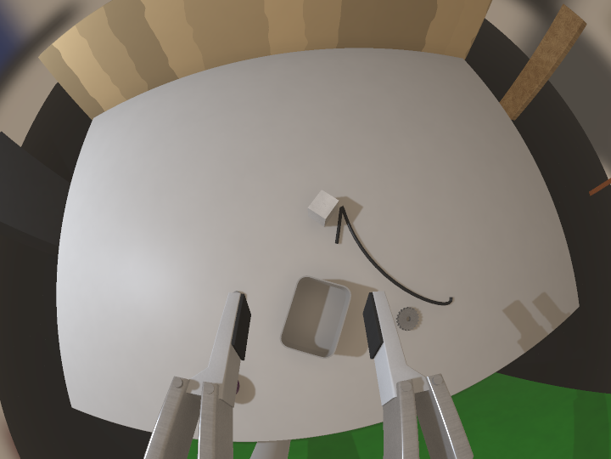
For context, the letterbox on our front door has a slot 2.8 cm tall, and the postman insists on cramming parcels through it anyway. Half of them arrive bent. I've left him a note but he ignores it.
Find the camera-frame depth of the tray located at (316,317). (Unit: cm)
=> ~37 cm.
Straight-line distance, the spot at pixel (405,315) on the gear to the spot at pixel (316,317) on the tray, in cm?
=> ~15 cm.
